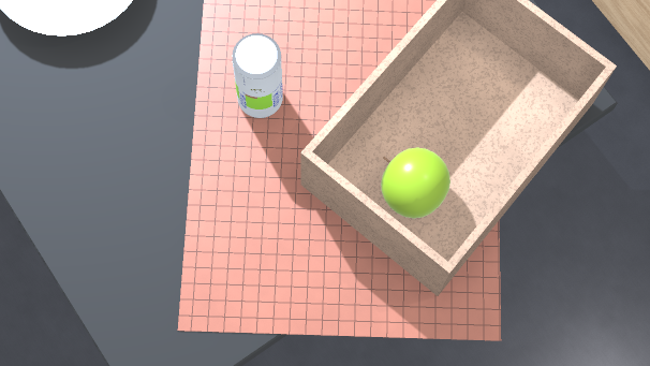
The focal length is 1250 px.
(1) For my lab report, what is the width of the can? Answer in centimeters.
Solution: 5 centimetres
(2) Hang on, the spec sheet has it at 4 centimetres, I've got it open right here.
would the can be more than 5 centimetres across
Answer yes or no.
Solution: no
